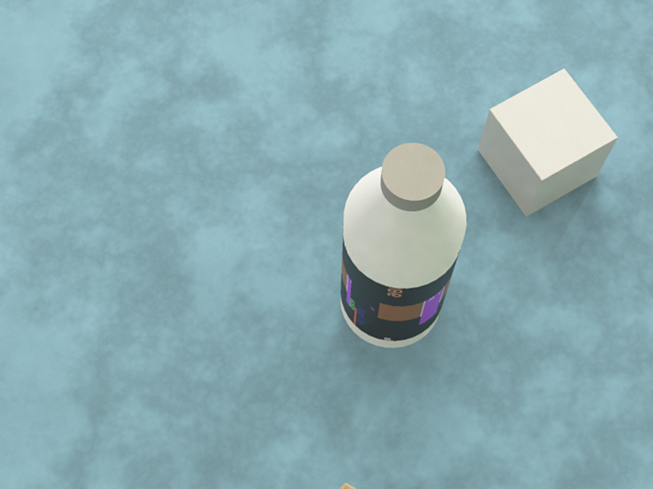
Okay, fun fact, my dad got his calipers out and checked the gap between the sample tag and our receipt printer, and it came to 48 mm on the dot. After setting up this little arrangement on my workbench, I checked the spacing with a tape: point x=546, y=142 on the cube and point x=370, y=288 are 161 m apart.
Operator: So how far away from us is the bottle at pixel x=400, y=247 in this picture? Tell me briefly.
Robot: Roughly 548 mm from the viewpoint.
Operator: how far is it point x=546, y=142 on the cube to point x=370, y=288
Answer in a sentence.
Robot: Roughly 161 mm. The 161 m figure must have the wrong number or unit.
